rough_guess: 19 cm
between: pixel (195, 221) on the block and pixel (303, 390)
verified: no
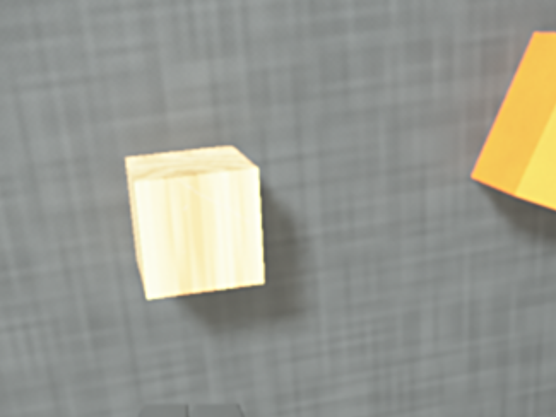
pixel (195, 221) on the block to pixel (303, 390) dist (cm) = 9.8
